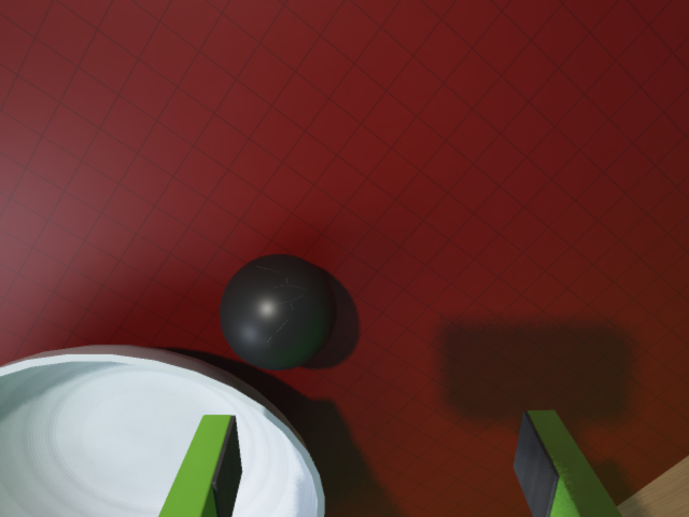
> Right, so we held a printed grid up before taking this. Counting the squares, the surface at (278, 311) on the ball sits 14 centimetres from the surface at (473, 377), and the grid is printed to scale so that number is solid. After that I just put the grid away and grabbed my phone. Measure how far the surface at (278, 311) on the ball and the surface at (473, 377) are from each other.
14 centimetres, as you mentioned.
